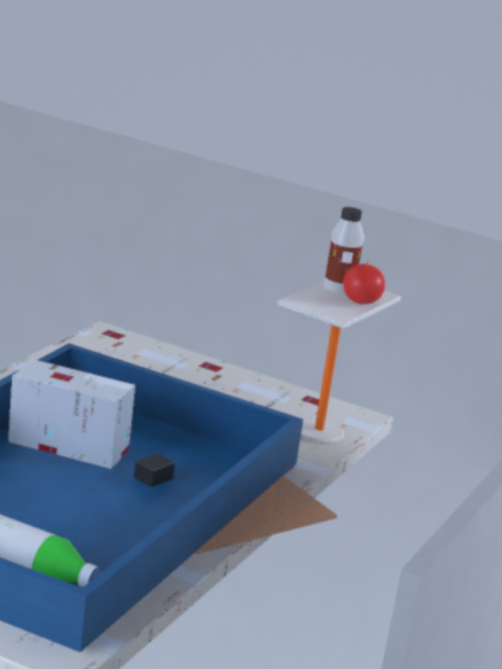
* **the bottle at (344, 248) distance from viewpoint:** 2.22 m
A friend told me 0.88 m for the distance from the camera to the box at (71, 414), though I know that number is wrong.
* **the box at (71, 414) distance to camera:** 2.09 m
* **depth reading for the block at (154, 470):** 2.06 m
